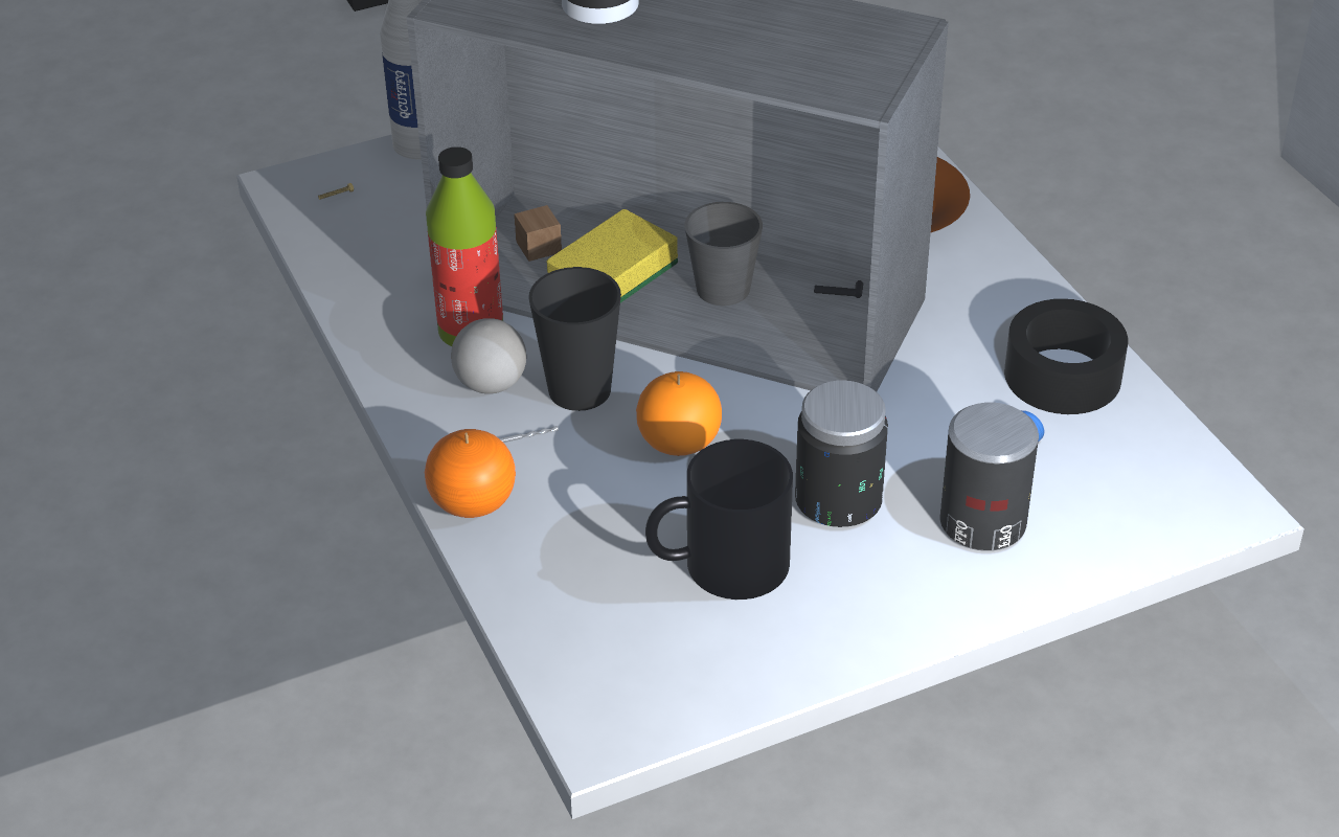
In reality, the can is 0.07 metres wide.
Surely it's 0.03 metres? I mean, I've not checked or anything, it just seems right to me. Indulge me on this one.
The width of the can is 0.07 metres.
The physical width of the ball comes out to 0.07 metres.
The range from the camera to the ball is 1.99 metres.
